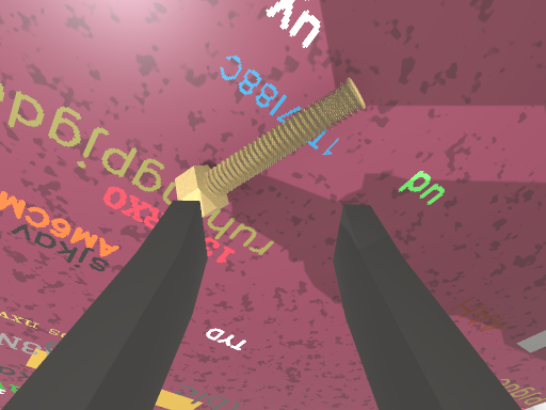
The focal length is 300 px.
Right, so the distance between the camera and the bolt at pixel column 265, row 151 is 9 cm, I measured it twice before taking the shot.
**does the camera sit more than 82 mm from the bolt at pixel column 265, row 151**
Yes

